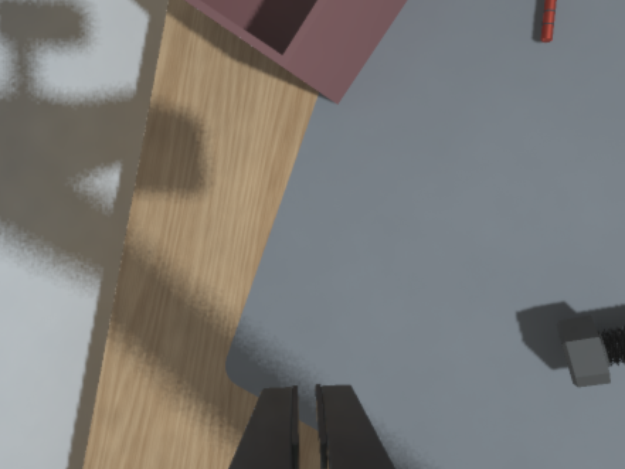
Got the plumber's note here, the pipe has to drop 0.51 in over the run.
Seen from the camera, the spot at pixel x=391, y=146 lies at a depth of 13.9 in.
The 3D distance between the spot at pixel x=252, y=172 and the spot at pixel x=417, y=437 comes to 8.1 in.
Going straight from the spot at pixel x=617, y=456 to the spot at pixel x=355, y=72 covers 10.6 in.
